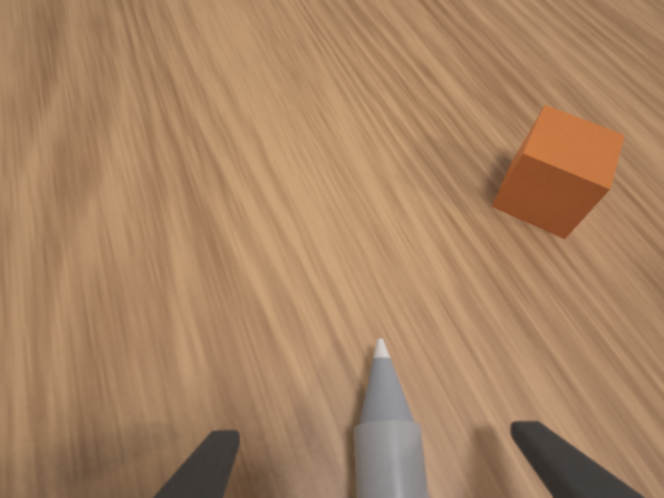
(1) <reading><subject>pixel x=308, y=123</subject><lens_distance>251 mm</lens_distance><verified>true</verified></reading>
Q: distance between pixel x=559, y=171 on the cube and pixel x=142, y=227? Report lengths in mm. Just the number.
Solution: 187
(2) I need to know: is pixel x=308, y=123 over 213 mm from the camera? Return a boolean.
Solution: true
